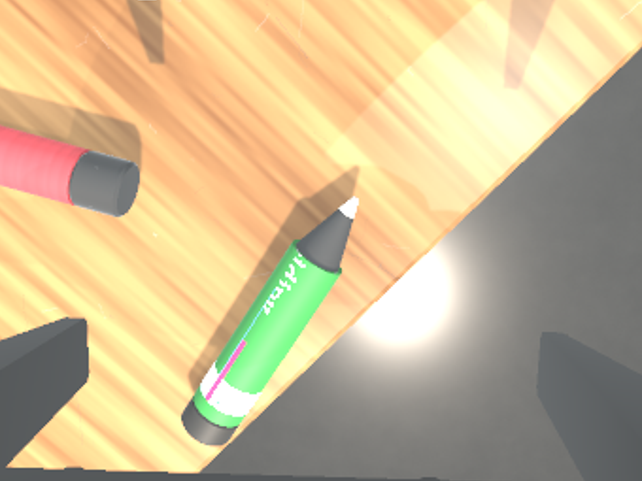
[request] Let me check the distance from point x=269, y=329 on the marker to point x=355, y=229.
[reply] Roughly 1.6 inches
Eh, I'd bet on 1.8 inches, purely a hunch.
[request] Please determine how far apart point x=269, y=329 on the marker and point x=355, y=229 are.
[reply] Roughly 1.6 inches
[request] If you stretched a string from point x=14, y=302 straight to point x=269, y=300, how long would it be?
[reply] Roughly 3.6 inches
